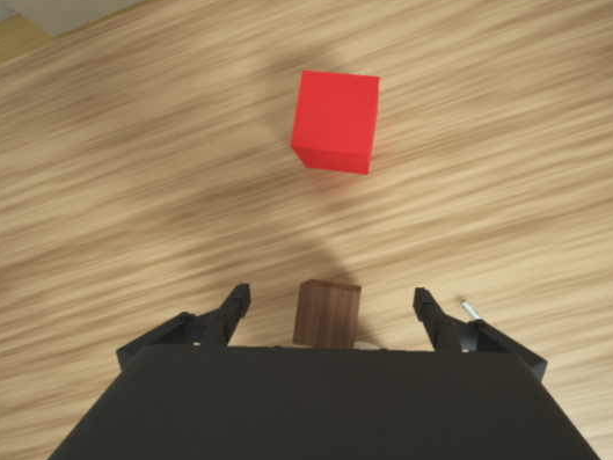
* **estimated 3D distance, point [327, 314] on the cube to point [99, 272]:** 20 cm.
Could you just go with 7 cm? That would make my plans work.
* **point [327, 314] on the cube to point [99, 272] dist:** 20 cm.
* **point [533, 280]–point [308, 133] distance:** 18 cm.
